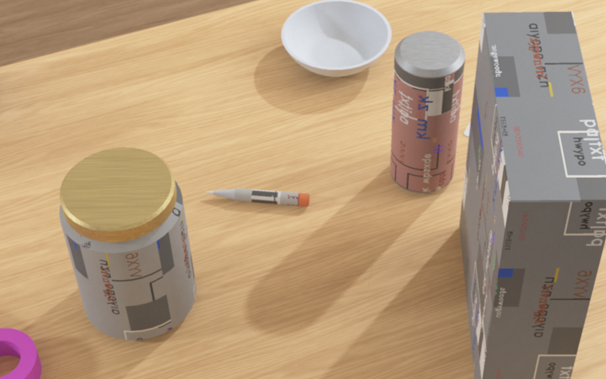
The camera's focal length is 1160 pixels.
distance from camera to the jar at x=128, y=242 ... 77.9 cm
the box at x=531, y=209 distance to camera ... 65.7 cm
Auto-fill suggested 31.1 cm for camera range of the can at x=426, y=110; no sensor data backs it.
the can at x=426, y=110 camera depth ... 87.9 cm
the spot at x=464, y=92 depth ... 103.4 cm
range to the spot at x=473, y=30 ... 109.2 cm
